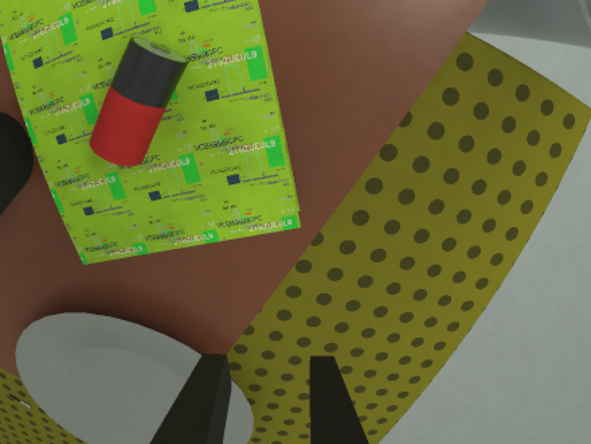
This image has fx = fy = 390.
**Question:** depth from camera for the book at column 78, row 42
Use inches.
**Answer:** 7.2in

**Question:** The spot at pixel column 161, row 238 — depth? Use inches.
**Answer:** 9.6in

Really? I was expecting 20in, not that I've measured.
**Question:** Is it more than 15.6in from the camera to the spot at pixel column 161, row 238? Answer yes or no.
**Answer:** no

